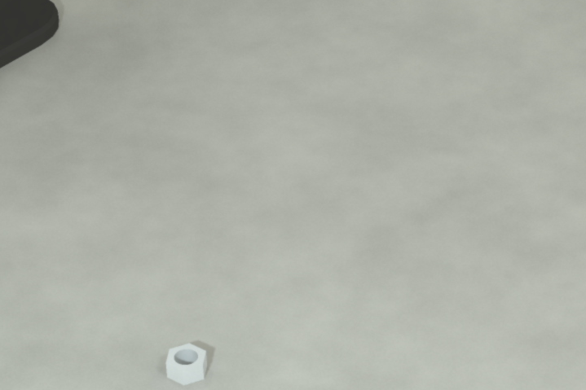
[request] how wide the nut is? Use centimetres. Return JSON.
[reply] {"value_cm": 1.7}
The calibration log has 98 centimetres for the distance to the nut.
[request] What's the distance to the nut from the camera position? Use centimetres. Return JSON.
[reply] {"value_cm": 98}
